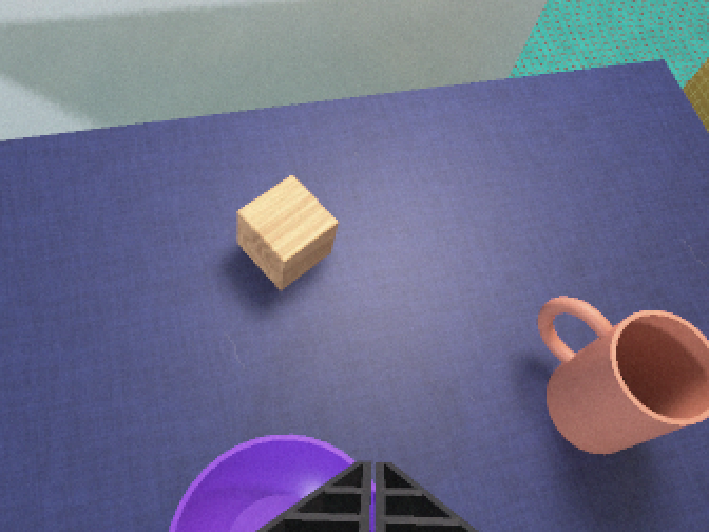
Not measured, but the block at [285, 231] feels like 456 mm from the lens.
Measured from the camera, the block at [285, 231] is 413 mm away.
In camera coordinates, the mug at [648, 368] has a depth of 423 mm.
